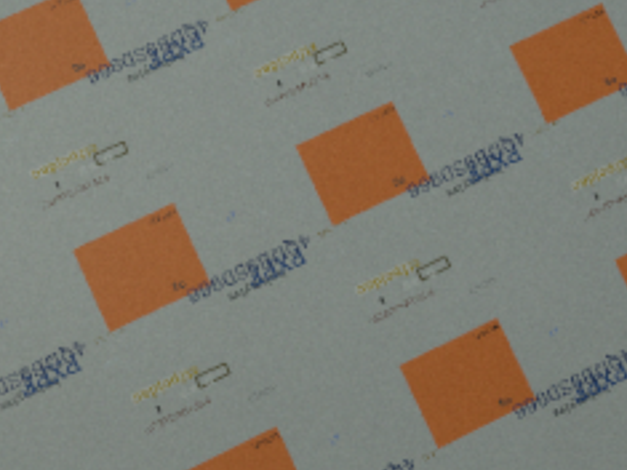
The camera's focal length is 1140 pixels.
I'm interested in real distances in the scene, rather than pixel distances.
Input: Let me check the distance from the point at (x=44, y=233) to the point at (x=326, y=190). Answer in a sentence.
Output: It's about 6.9 cm.
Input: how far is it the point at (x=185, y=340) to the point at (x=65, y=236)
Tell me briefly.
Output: Roughly 3.9 cm in a straight line.
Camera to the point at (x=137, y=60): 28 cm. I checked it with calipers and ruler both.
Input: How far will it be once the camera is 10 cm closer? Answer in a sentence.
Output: That would be 18 cm.
